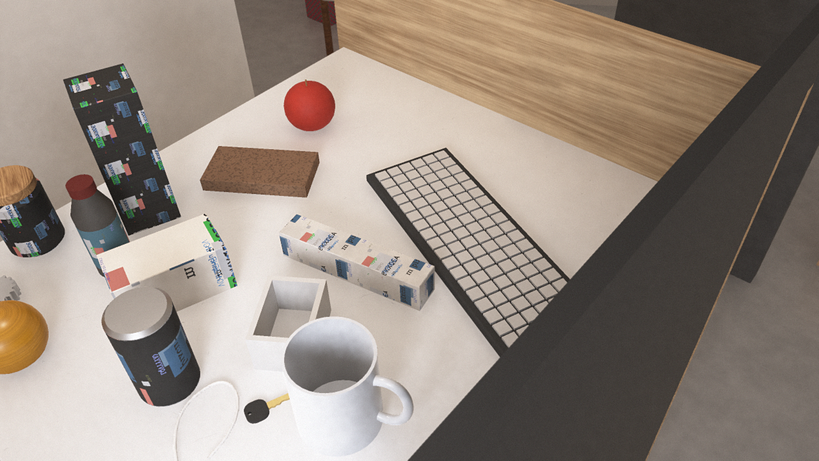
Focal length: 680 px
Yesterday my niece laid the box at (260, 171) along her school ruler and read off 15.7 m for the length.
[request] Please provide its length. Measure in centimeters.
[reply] 15.7 m can't be right. It looks like about 15.7 cm.
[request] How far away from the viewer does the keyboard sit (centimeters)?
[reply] 85.3 cm
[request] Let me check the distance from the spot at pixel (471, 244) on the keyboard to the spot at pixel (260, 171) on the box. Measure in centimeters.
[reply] 32.2 cm
